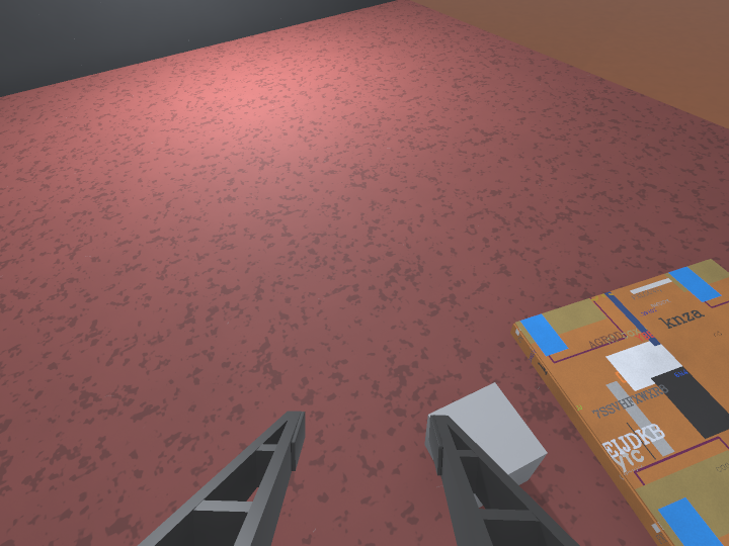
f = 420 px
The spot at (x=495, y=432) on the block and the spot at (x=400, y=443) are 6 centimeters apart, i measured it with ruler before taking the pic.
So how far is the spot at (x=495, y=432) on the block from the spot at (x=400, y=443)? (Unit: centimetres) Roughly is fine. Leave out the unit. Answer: 6
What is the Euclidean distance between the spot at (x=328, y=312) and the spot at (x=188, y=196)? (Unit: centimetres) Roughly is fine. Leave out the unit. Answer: 21
